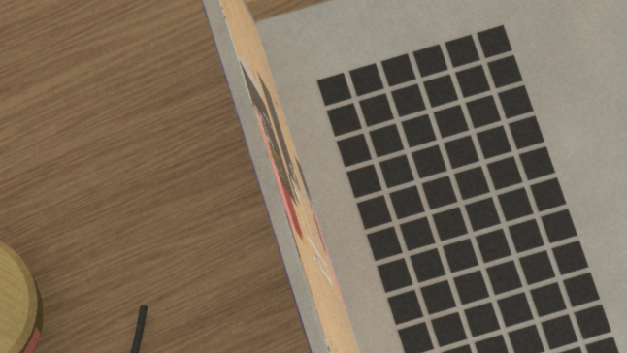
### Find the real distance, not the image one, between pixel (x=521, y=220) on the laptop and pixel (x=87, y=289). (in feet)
0.8

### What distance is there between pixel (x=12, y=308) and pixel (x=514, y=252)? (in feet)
0.9

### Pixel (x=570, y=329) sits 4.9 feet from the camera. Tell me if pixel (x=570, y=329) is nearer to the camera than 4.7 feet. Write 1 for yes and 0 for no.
0

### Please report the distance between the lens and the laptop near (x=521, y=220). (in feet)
5

